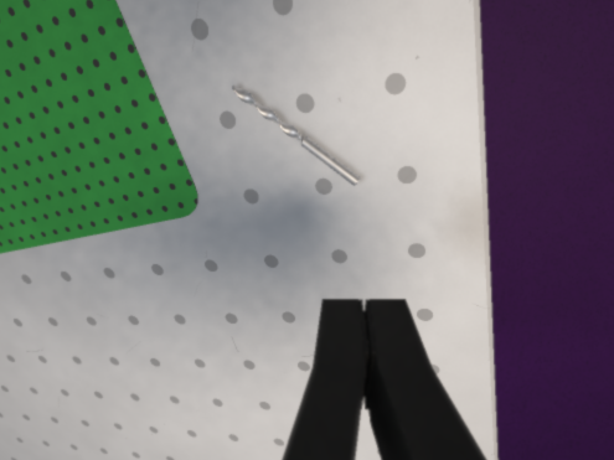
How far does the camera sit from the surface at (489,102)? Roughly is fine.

26in

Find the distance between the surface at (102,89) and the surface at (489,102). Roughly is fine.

27in

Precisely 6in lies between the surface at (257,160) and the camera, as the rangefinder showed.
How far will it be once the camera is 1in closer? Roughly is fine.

5in

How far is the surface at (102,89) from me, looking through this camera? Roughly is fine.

6in

